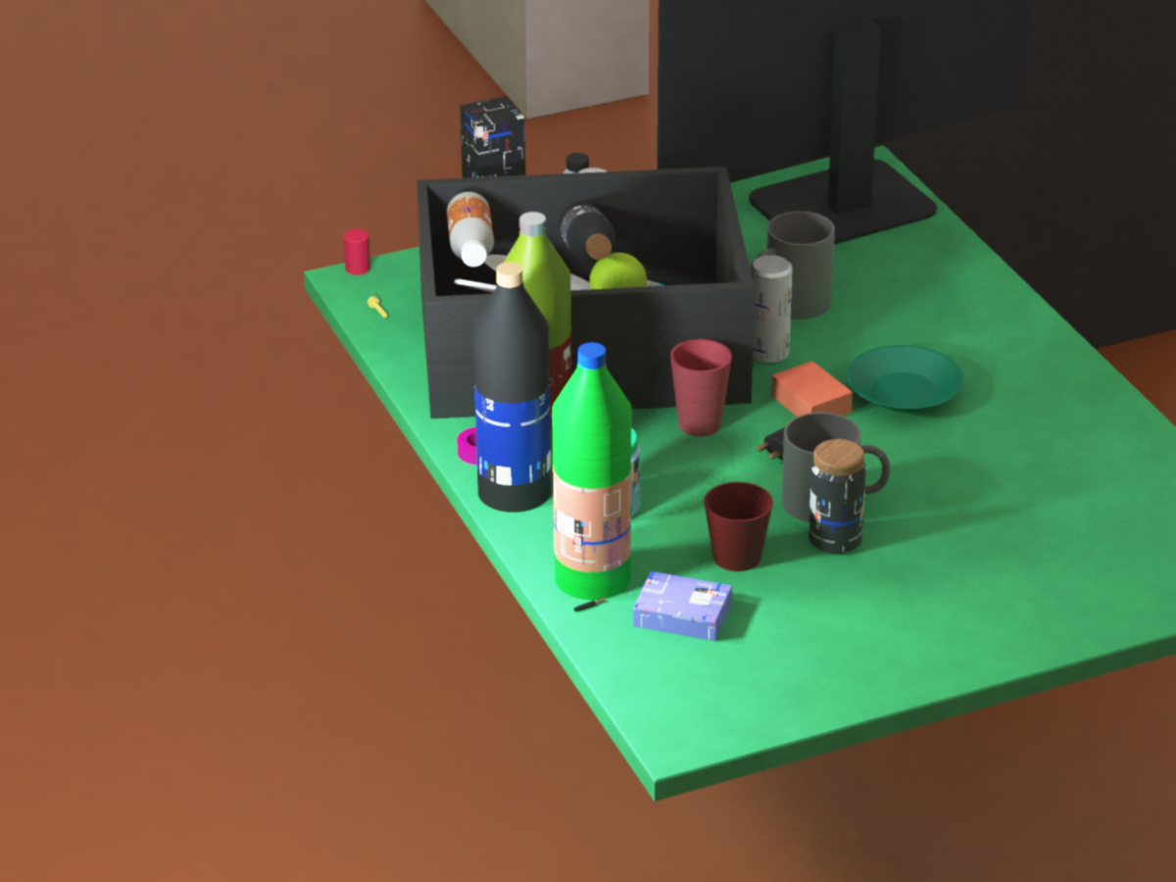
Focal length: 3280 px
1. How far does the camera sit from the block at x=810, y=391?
13.3 ft.
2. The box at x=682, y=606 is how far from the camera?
12.1 ft.
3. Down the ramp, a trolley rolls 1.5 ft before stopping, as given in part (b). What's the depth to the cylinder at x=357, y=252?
14.2 ft.
